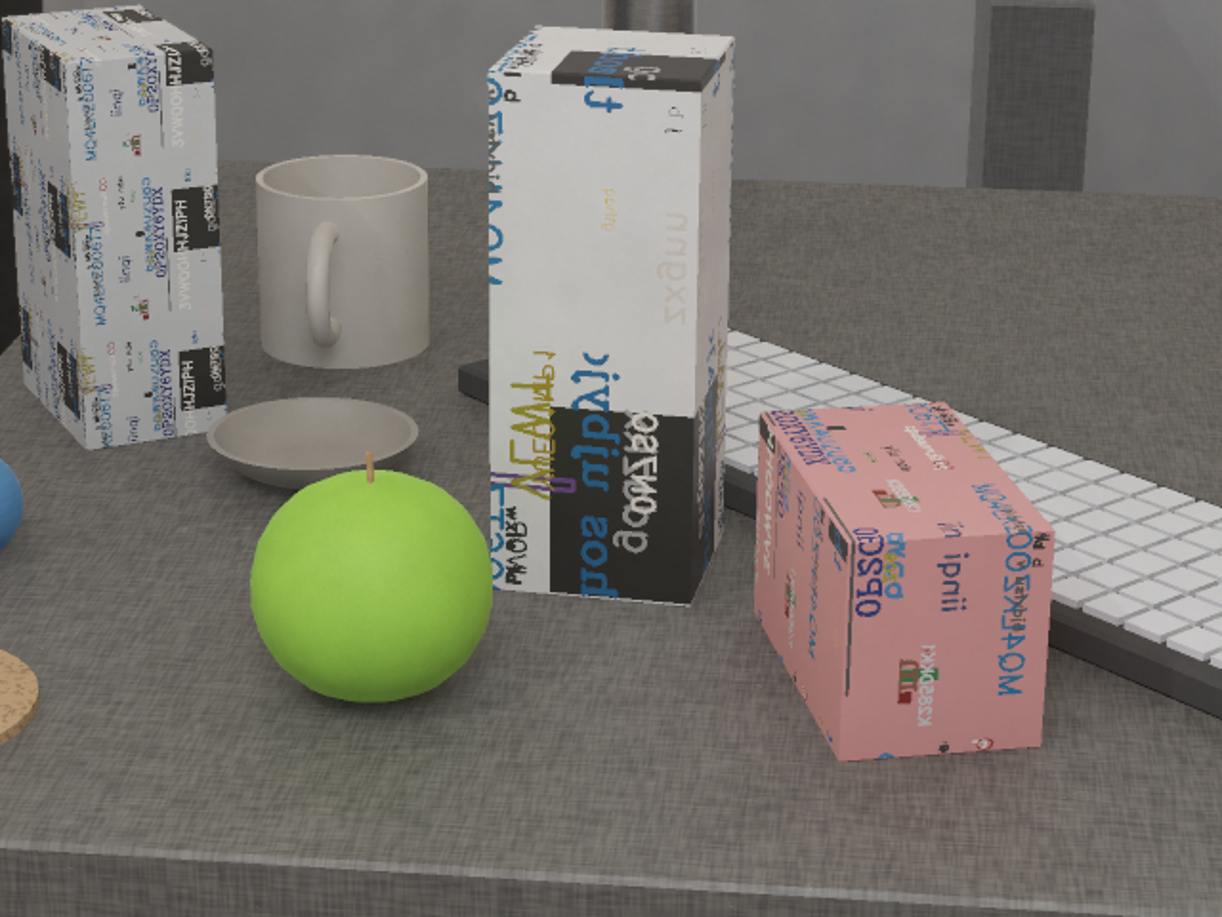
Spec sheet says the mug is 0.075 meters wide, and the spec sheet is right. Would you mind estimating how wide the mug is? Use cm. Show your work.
True size = 7.5 cm (as stated)
Answer: 7.5 cm
